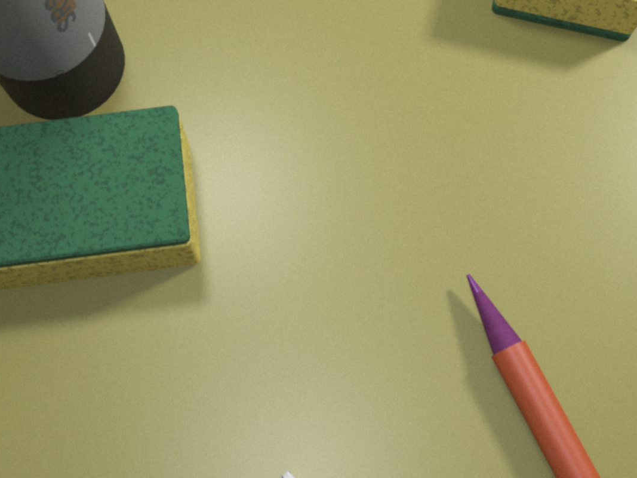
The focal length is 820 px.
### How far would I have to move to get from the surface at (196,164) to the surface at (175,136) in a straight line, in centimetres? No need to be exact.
Around 4 centimetres.

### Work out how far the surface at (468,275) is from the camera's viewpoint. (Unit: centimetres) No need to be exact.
Its depth is about 36 centimetres.

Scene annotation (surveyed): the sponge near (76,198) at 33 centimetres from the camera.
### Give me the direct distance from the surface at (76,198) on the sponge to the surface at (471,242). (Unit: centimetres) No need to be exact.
17 centimetres

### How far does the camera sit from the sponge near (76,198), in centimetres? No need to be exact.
Depth: 33 centimetres.

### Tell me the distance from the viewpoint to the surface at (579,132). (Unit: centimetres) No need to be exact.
Depth: 38 centimetres.

